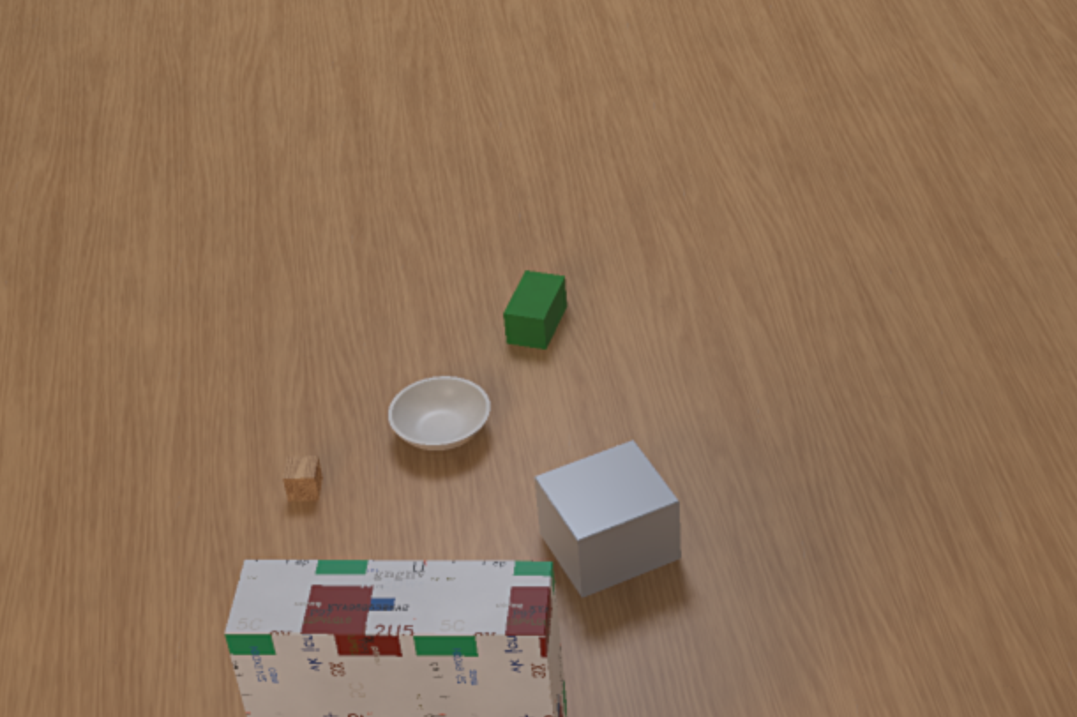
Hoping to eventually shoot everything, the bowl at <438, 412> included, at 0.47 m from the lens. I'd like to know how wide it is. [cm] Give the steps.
Distance: about 162.3 cm
Edges: (389, 413), (488, 413)
Span in pixels = 488 - 389 = 99 px
Focal length: about 1910 px
Actual span = distance * span in pixels / focal length = 162.3 * 99 / 1910 = 8.4 cm
